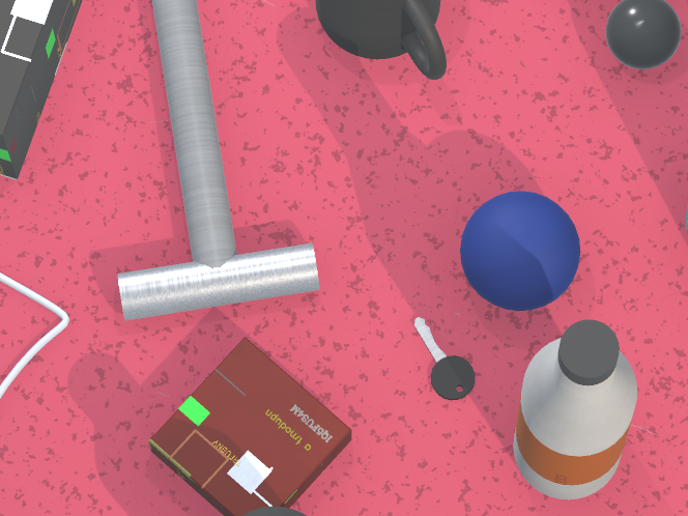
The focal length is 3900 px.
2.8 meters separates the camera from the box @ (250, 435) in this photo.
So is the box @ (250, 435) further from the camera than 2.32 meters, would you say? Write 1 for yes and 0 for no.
1
